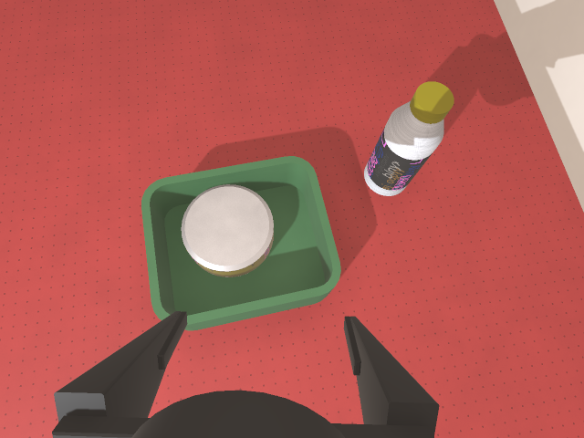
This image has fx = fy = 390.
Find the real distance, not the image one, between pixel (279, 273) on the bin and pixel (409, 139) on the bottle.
Straight line: 171 mm.
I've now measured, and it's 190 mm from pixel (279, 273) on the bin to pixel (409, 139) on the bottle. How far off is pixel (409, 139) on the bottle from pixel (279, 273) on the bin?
Based on your figure, 190 mm.
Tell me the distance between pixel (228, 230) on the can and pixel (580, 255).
I get 402 mm.
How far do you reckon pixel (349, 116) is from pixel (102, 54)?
333 mm
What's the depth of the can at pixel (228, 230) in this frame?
The camera is 394 mm from the can at pixel (228, 230).
